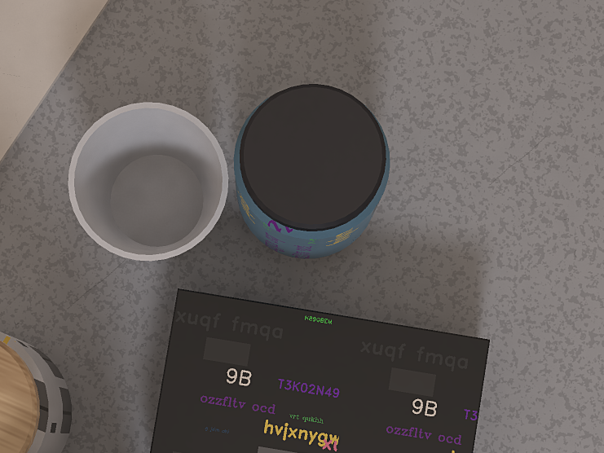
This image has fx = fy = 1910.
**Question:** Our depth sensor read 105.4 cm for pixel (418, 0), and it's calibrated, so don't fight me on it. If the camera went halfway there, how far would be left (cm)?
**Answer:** 52.7

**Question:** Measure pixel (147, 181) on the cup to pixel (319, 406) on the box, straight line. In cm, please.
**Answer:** 16.2

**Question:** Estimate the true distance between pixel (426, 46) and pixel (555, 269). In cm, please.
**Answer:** 14.1

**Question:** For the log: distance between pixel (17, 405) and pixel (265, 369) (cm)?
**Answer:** 14.3

